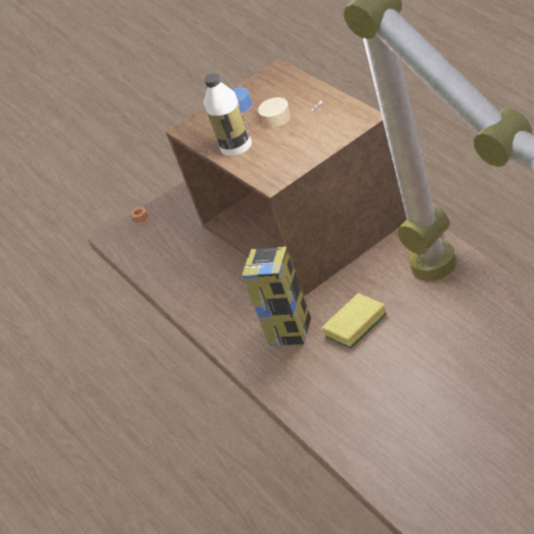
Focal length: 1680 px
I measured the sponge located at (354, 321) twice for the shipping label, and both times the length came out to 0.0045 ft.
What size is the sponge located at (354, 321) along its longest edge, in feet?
I think there's been a mix-up: it looks like 0.4 ft, not 0.0045 ft.
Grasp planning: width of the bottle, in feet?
0.2 ft.
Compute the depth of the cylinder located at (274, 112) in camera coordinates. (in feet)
11 ft.
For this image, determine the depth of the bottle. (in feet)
10.7 ft.
